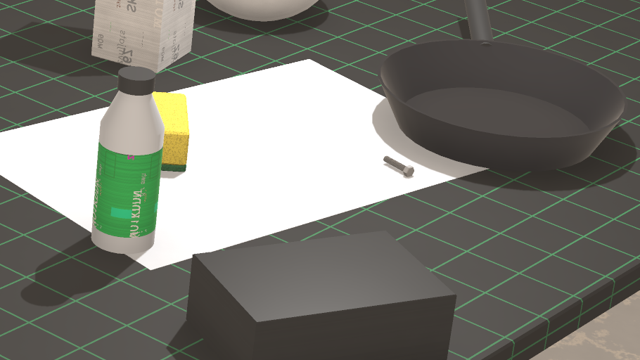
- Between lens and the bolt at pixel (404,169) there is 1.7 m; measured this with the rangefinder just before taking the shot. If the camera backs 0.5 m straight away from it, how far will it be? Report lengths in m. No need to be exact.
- 2.2 m
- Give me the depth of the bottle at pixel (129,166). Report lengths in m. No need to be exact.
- 1.5 m
